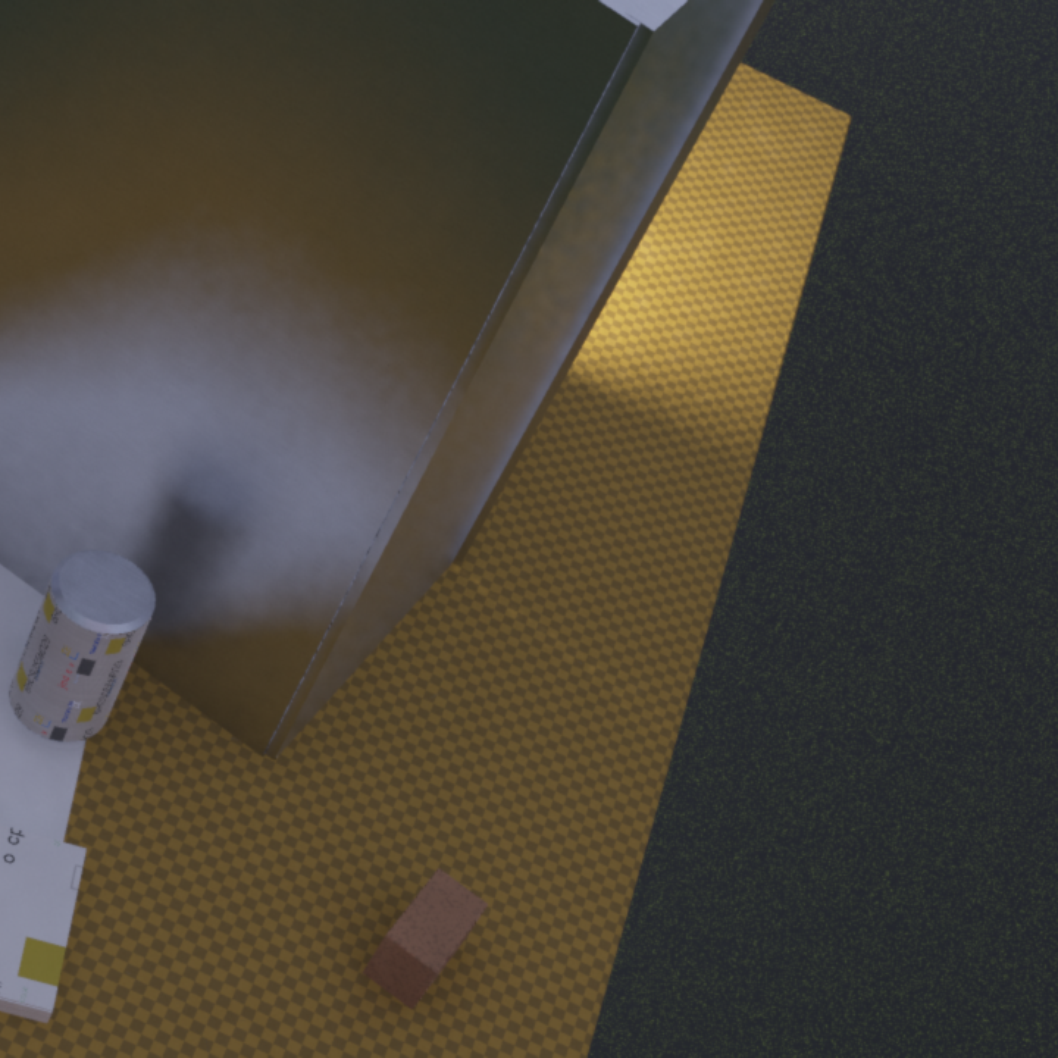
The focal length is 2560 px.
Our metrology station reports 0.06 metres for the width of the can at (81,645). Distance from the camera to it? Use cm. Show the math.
True size ≈ 6.0 cm, as given
Endpoints: (33, 628), (129, 665)
Size in pixels = √((129 − 33)² + (665 − 628)²) = 103 px
Distance from the camera = focal length × true size ÷ size in pixels = 2560 × 6.0 ÷ 103 = 149.1 cm
